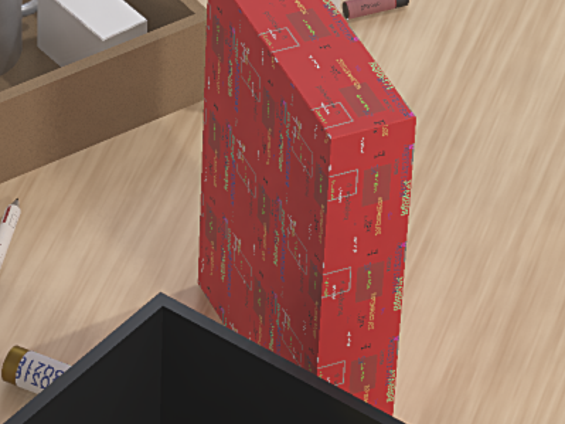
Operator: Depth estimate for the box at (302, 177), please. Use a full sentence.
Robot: The box at (302, 177) has a depth from the camera of 2.56 m.
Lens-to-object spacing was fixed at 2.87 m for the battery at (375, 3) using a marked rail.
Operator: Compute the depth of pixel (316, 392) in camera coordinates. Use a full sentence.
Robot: The distance between the lens and pixel (316, 392) is 2.35 m.
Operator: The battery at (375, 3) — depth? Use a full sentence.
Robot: The depth of the battery at (375, 3) is 2.87 m.
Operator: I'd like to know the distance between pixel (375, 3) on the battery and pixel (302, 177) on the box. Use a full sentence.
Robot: Going straight from pixel (375, 3) on the battery to pixel (302, 177) on the box covers 0.48 m.
